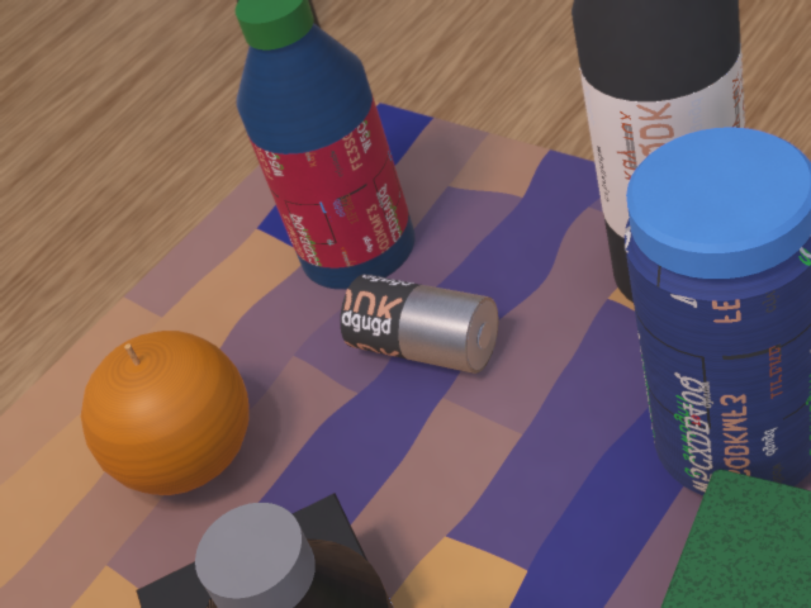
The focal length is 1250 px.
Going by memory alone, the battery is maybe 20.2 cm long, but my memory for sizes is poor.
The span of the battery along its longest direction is 6.8 cm.
